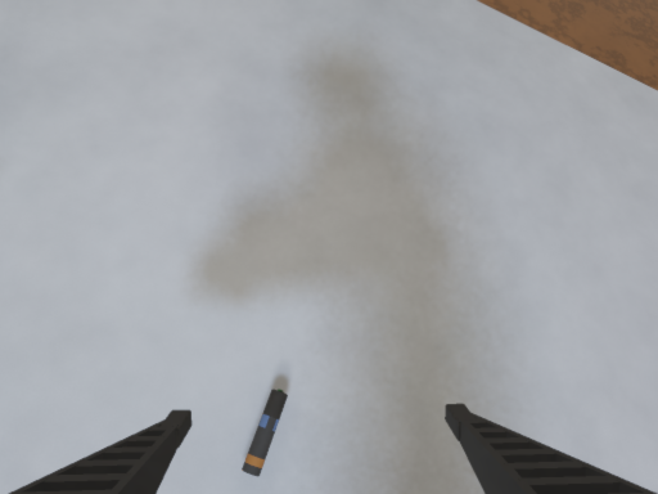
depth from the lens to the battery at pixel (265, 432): 20.9 centimeters
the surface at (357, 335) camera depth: 25.4 centimeters
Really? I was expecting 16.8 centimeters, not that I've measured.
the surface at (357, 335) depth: 25.4 centimeters
